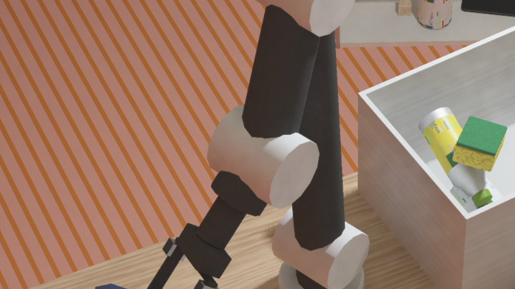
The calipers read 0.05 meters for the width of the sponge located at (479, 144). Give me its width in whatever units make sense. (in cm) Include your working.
Physical size = 5.0 cm, as given
No estimate is needed, so the answer is 5.0 cm.
